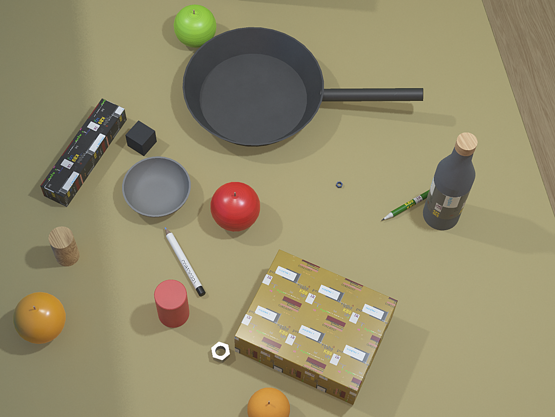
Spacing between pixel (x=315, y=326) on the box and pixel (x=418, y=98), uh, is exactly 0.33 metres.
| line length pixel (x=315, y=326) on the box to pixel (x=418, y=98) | 0.33 metres |
